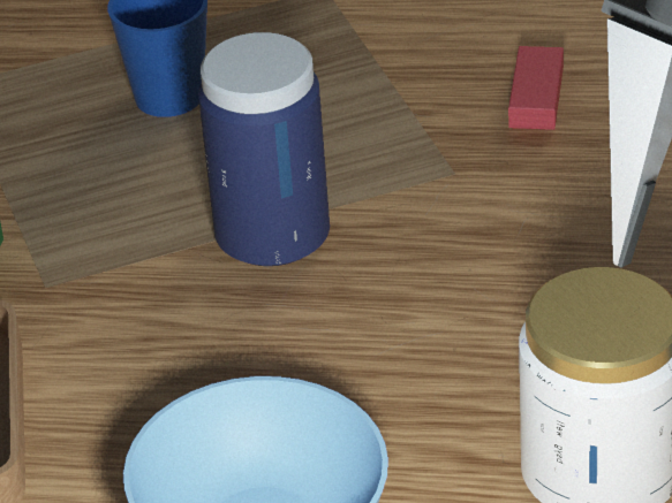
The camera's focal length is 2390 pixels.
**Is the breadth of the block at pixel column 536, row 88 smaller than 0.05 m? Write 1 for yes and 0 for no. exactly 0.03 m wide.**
1

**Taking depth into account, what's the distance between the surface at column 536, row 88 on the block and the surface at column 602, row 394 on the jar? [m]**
Approx. 0.38 m

